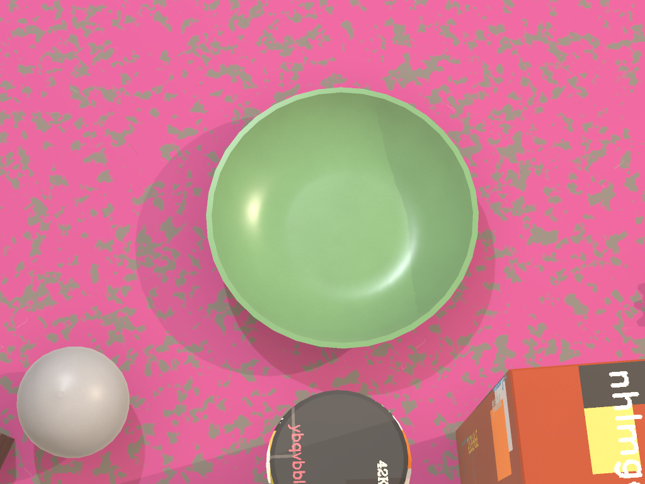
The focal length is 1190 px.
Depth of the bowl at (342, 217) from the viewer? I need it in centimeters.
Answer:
66 centimeters
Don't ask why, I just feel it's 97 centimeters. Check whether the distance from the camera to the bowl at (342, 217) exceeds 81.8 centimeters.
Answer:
no
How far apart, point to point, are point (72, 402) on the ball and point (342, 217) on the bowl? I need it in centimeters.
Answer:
18 centimeters
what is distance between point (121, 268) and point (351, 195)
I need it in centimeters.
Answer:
13.4 centimeters
